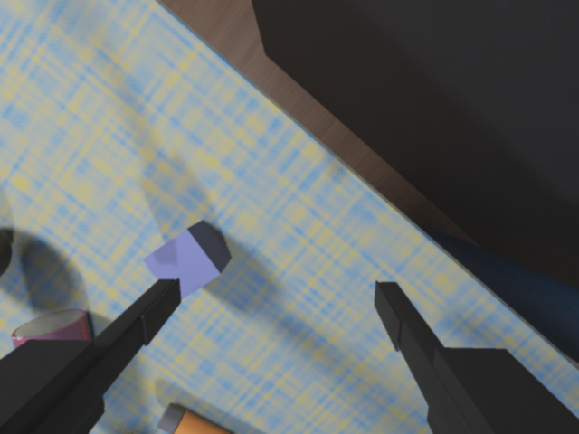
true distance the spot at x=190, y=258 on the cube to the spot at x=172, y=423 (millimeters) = 110
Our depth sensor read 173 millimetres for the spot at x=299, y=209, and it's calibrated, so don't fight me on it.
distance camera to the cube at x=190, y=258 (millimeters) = 150
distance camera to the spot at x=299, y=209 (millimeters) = 173
